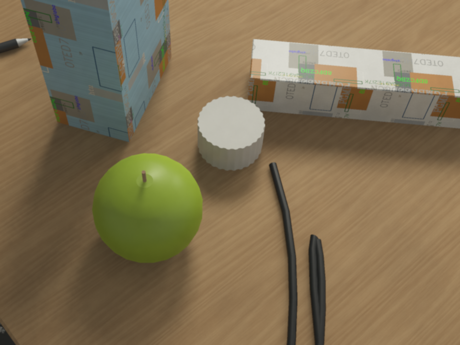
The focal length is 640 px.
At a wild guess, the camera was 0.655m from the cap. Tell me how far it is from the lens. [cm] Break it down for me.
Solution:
Physical size: about 5.0 cm
Edges: (198, 133), (263, 133)
Apparent size = 263 - 198 = 65 px
Distance from the camera = focal length * physical size / apparent size = 640 * 5.0 / 65 = 49.2 cm
